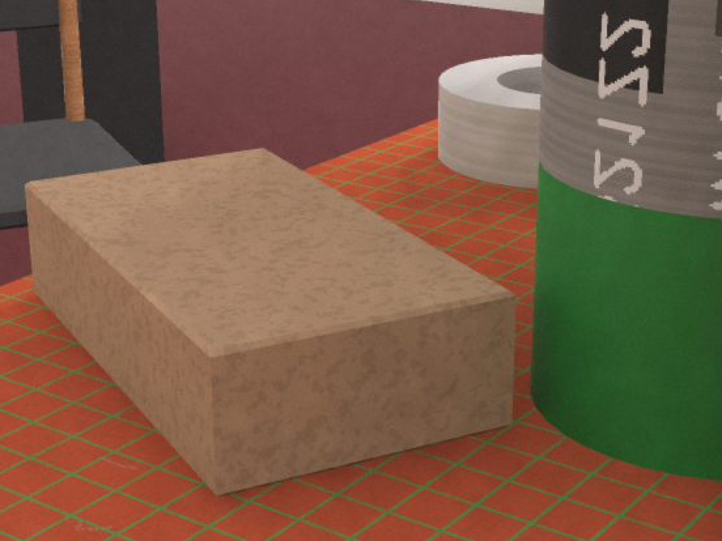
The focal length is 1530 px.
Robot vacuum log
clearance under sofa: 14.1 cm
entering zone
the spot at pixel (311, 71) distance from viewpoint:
468.1 cm.
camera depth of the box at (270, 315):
22.4 cm.
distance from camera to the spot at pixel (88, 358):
26.7 cm.
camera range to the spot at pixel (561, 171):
22.7 cm.
